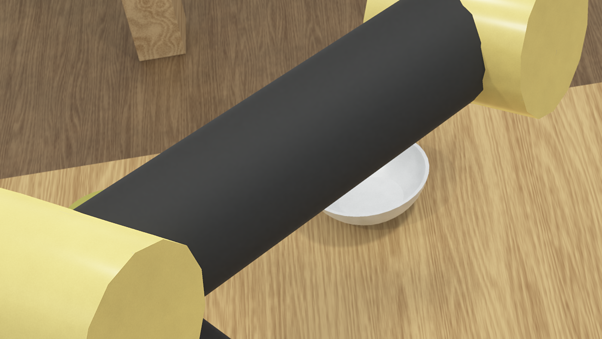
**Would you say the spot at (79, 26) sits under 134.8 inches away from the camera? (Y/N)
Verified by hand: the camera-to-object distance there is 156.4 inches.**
N

